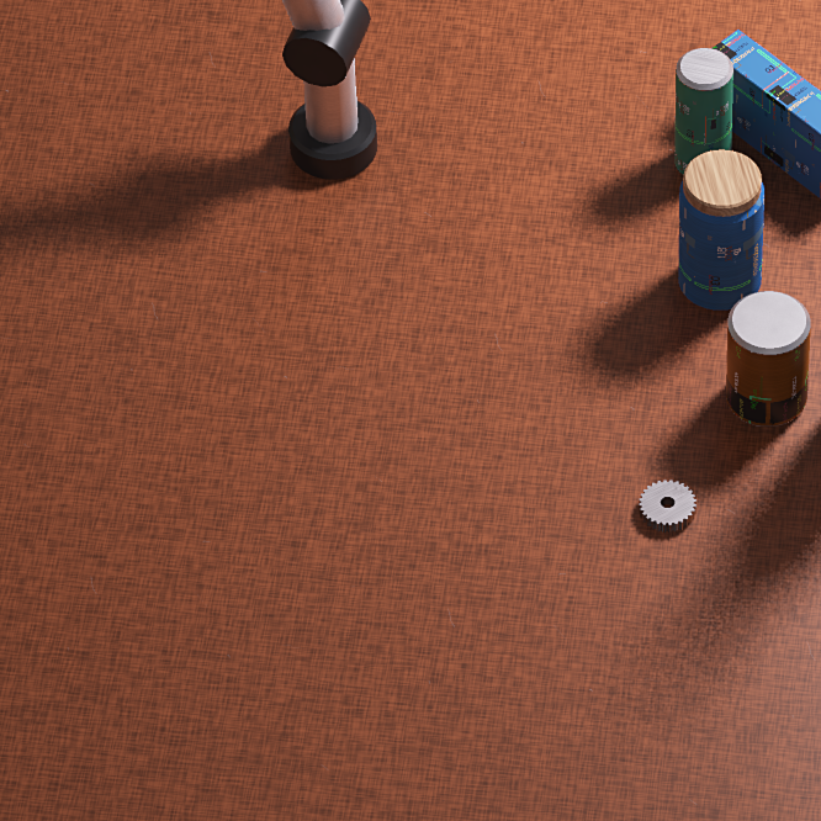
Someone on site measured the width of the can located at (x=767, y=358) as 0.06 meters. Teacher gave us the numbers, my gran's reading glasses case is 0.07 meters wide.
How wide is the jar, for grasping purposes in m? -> 0.06
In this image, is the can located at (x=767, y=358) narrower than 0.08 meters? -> Yes
